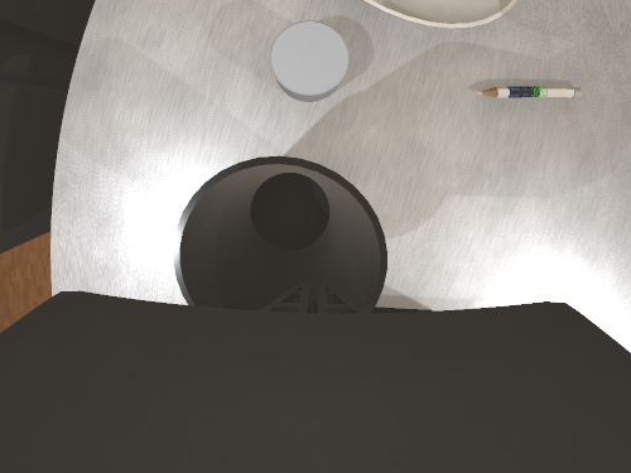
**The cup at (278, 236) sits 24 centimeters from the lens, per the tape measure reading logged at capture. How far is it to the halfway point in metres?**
0.12 m

